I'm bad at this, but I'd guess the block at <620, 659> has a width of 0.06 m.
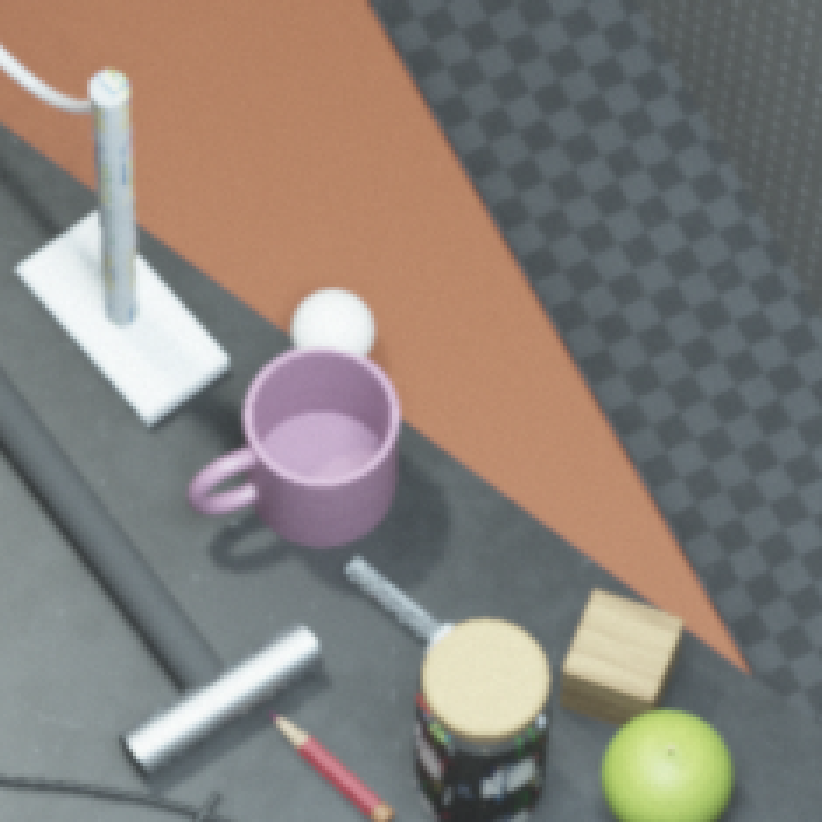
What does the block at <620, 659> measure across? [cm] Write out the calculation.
Distance from the camera ≈ 349.9 cm
Edge pixels: (574, 647), (667, 678)
Apparent span = sqrt((667 - 574)^2 + (678 - 647)^2) = 98 px
Focal length ≈ 6880 px
Physical span = distance from the camera * apparent span / focal length = 349.9 * 98 / 6880 = 5.0 cm
